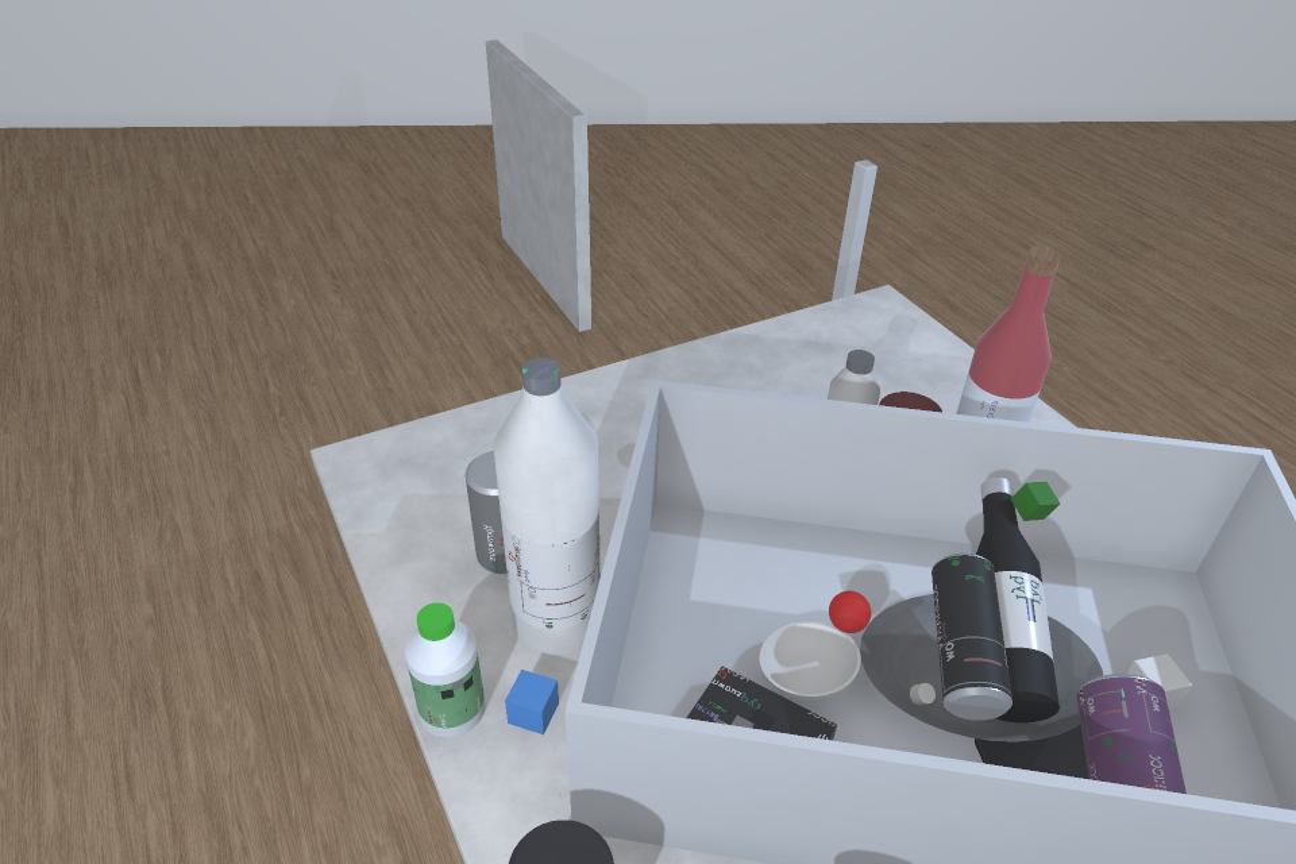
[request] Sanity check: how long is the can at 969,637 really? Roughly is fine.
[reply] 5 inches
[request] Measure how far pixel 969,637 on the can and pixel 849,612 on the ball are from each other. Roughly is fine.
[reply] 5 inches
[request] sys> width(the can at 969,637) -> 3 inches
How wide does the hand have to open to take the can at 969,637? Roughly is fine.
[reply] 3 inches
